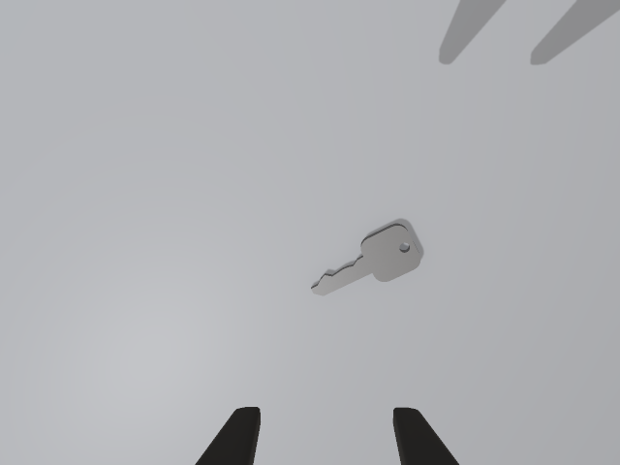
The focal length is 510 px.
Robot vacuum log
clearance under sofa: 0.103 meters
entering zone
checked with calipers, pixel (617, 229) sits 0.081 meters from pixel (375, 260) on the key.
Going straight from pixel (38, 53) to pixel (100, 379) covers 0.121 meters.
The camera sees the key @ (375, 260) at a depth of 0.175 meters.
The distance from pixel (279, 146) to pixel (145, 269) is 0.067 meters.
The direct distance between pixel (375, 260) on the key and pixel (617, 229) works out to 0.081 meters.
